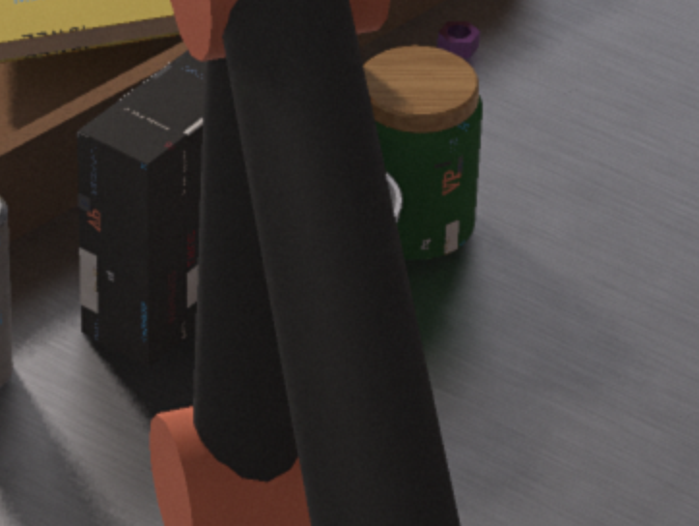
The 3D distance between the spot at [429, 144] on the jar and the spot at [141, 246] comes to 0.21 m.
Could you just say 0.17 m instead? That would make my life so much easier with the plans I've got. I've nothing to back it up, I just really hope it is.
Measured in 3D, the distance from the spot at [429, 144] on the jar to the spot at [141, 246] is 0.21 m.
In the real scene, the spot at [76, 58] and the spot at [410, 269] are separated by 0.32 m, point to point.
